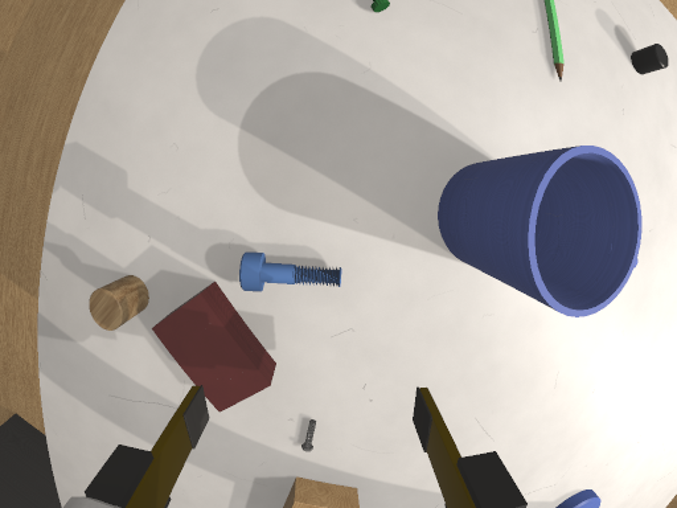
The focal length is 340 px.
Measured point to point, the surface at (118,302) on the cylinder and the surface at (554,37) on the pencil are 342 mm apart.
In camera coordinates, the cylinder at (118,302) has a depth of 166 mm.
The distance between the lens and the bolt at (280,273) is 187 mm.
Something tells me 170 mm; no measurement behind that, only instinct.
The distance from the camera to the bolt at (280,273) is 187 mm.
